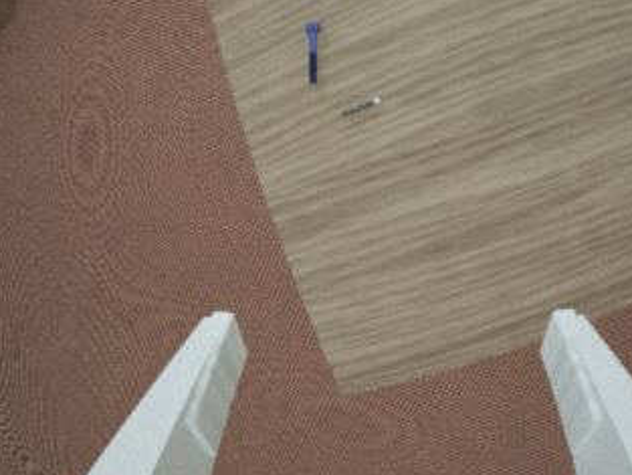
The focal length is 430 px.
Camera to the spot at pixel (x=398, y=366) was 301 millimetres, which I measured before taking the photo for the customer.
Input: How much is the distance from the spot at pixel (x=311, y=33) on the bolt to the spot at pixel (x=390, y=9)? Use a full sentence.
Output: The 3D distance between the spot at pixel (x=311, y=33) on the bolt and the spot at pixel (x=390, y=9) comes to 59 millimetres.
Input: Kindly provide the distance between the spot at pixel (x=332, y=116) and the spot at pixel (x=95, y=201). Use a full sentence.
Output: In the real scene, the spot at pixel (x=332, y=116) and the spot at pixel (x=95, y=201) are separated by 1165 millimetres, point to point.
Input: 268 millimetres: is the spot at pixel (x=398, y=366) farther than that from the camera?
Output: yes
